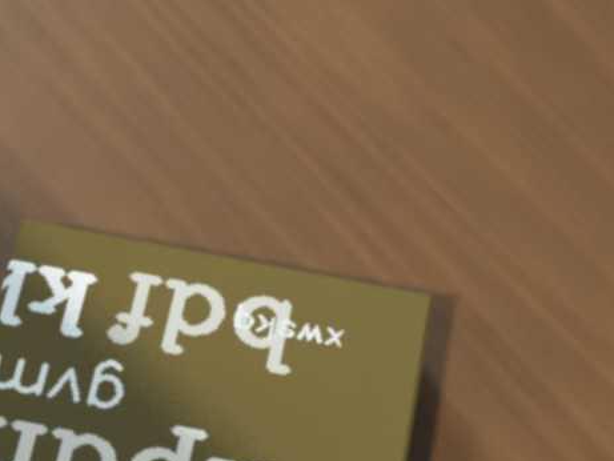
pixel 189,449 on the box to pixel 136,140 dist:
9.1 cm
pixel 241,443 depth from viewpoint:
39.4 cm
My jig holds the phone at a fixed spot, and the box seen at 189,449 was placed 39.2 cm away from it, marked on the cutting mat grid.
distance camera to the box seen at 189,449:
39.2 cm
